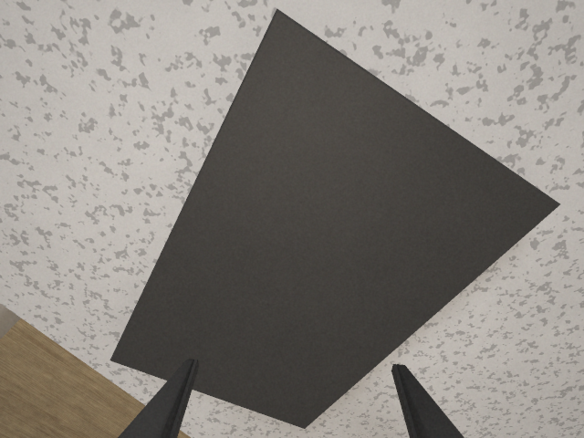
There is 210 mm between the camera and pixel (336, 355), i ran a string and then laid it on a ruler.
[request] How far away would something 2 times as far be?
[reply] 420 mm
